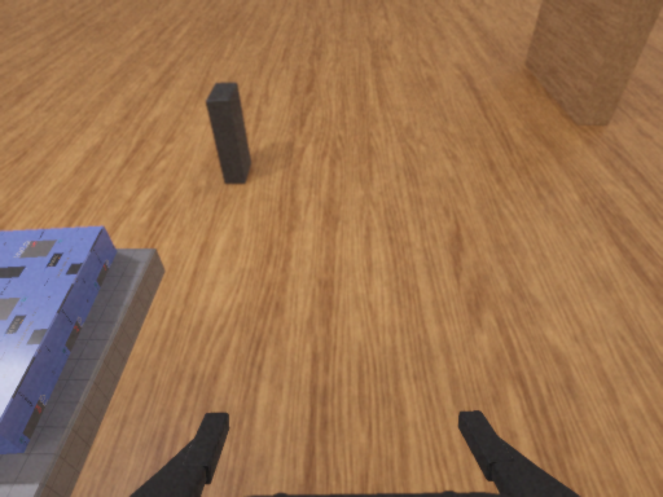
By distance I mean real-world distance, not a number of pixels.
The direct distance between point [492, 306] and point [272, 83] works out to 160 cm.
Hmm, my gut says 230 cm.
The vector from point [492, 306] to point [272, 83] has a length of 160 cm.
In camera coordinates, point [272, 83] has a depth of 211 cm.
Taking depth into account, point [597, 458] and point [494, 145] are 115 cm apart.
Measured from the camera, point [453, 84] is 205 cm away.
